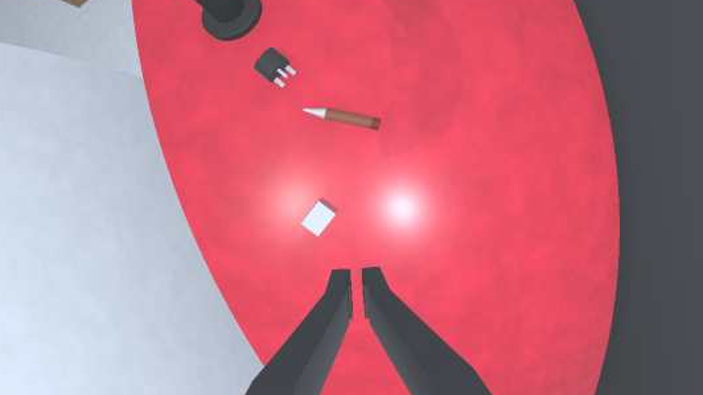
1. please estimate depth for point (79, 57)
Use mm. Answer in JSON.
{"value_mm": 984}
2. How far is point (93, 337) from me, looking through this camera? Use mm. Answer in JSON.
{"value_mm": 370}
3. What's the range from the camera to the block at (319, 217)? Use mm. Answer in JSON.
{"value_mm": 396}
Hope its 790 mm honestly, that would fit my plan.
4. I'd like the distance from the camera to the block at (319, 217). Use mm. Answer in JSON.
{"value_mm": 396}
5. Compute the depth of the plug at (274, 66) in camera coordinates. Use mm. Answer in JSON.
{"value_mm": 337}
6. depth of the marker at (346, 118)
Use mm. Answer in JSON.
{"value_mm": 373}
